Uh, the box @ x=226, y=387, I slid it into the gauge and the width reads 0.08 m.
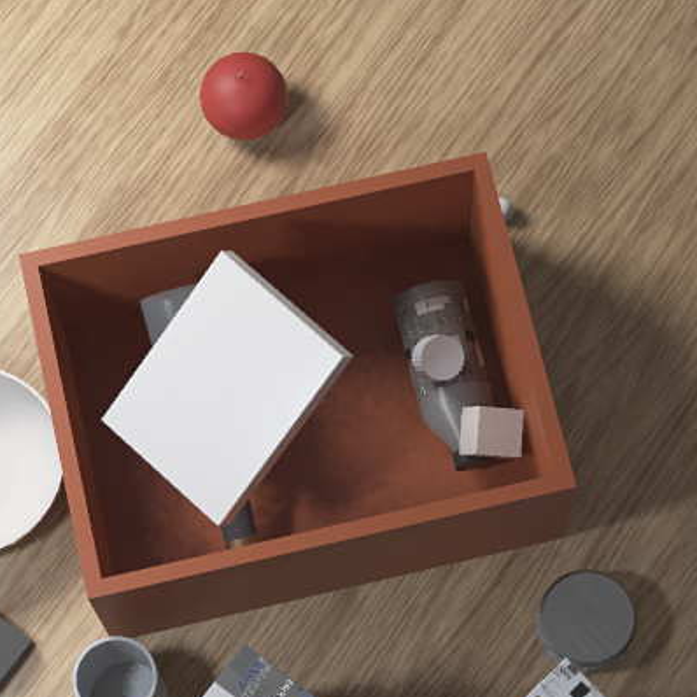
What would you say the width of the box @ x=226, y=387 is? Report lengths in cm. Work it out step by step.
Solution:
True size: about 8.0 cm (your figure)
So the width is 8.0 cm.
